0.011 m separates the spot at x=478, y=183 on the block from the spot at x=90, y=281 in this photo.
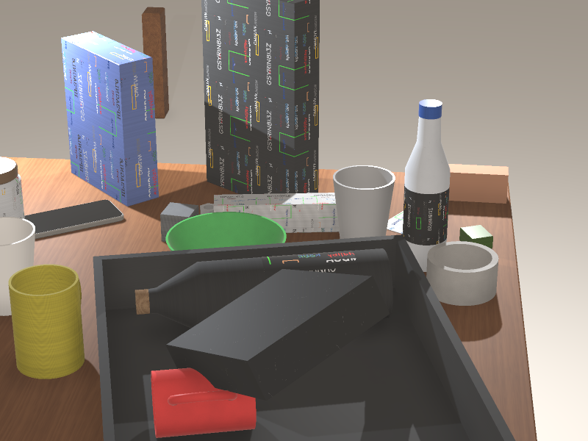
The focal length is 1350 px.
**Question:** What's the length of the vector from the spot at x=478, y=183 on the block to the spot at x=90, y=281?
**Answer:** About 0.61 m, going by the photo. Is 0.011 m a typo?

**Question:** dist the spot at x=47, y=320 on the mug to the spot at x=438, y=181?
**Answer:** 0.55 m

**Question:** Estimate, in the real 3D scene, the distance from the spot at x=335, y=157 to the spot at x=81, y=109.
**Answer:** 2.13 m

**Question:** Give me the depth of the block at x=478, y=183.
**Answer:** 2.02 m

